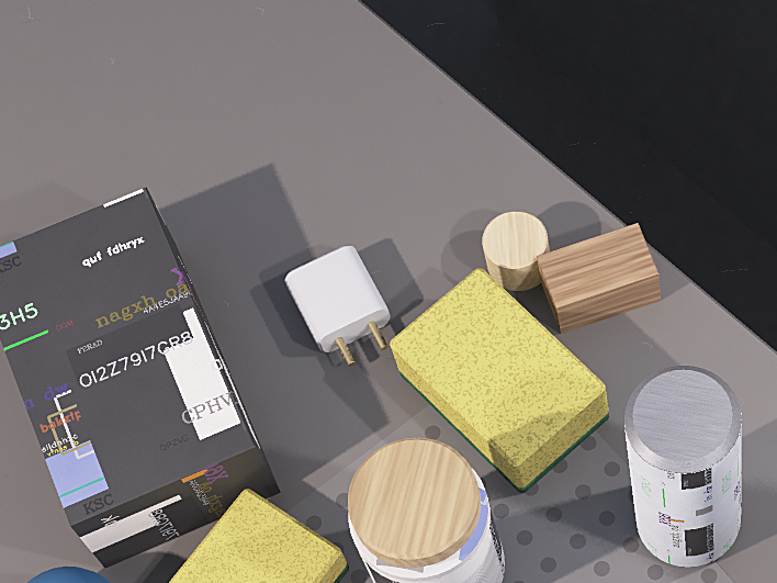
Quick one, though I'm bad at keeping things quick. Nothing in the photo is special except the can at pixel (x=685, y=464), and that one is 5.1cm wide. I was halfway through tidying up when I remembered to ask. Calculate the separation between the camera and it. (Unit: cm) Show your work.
Physical size = 5.1 cm (your figure)
Edge pixels: (630, 466), (741, 466)
Size in the image = 741 - 630 = 111 px
Focal length ≈ 2080 px
Distance from the camera = focal length * physical size / size in the image = 2080 * 5.1 / 111 = 95.6 cm
